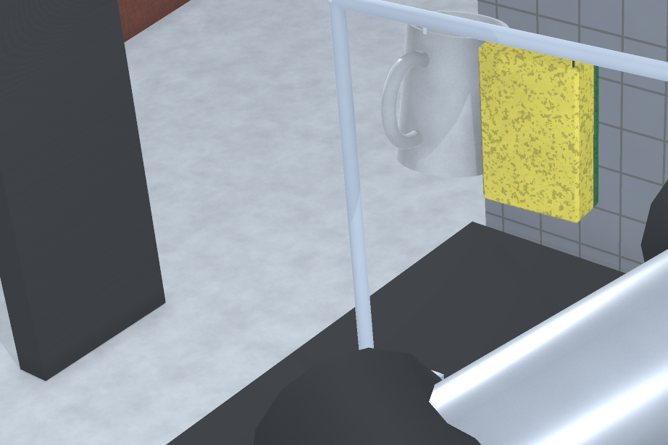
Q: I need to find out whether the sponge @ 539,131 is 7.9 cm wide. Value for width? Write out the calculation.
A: Distance from the camera ≈ 113.5 cm
Endpoints: (481, 131), (598, 132)
Apparent size = √((598 − 481)² + (132 − 131)²) = 117 px
Focal length ≈ 1740 px
True size = distance from the camera × apparent size / focal length = 113.5 × 117 / 1740 = 7.6 cm
